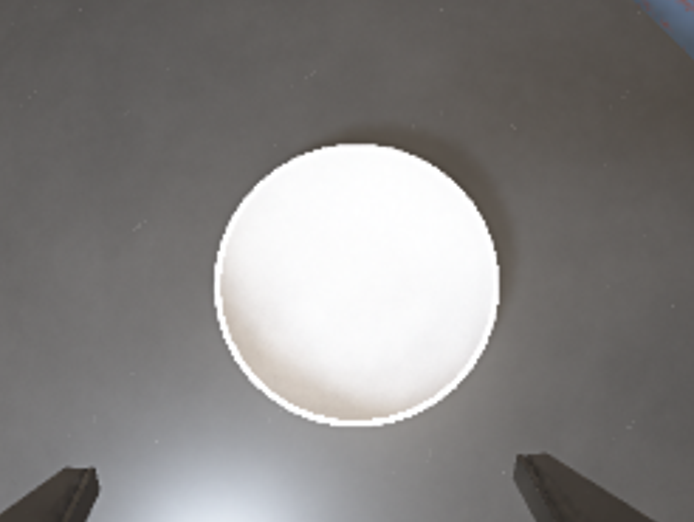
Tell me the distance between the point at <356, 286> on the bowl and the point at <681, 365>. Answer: Roughly 21.5 cm.
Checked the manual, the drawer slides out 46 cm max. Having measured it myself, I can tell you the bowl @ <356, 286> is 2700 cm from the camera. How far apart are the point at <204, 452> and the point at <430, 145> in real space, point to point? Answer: Roughly 23.7 cm.
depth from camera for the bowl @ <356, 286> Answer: Roughly 34.1 cm. The 2700 cm figure must have the wrong number or unit.
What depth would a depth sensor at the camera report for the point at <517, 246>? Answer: Roughly 34.3 cm.
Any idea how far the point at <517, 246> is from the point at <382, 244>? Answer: Roughly 8.3 cm.
